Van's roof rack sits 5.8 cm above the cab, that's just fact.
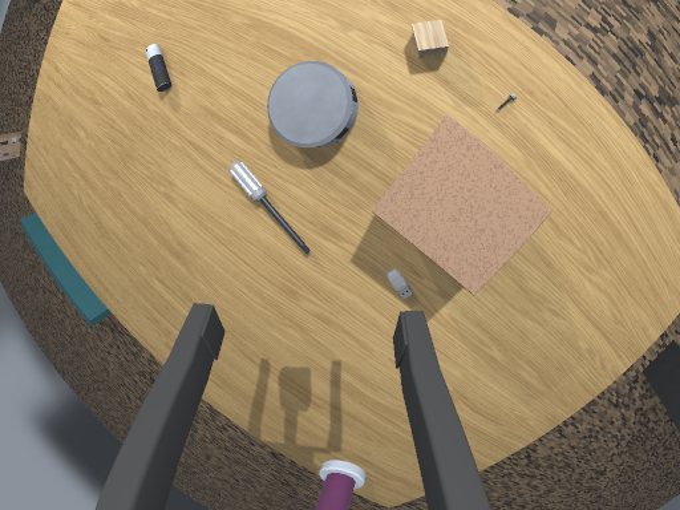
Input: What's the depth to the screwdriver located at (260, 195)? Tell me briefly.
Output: Approximately 32.1 cm.
